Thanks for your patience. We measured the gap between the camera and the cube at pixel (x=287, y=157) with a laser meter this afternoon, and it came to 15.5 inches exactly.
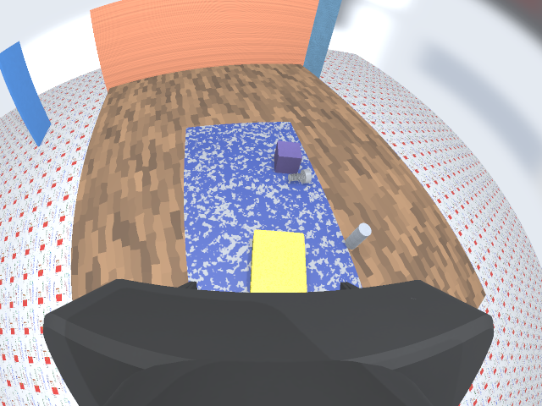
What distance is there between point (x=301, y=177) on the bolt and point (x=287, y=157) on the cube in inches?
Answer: 1.8 inches
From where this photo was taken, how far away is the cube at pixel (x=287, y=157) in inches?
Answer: 15.5 inches
